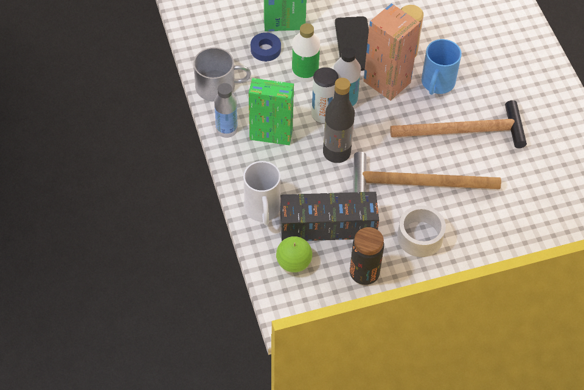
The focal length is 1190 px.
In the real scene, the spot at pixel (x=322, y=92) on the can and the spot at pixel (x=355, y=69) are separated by 0.09 meters, point to point.
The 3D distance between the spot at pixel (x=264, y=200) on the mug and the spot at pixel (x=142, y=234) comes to 1.16 meters.
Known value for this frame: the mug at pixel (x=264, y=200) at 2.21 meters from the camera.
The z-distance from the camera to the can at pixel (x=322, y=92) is 2.33 meters.
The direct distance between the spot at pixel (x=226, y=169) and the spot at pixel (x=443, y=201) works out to 0.43 meters.
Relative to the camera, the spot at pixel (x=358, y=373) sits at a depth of 2.18 meters.
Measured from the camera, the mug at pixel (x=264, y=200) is 2.21 meters away.
